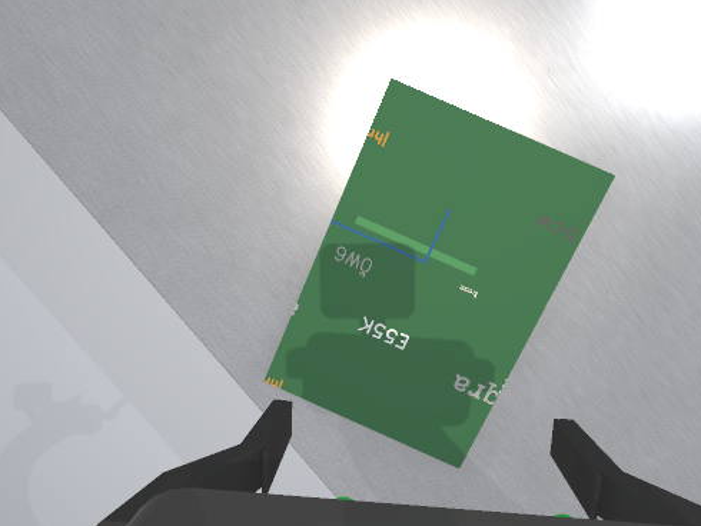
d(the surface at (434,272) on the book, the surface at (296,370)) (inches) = 5
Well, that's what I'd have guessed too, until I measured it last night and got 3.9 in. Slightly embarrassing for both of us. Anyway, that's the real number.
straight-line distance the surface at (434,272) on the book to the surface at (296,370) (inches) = 3.9
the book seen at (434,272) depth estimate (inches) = 9.6
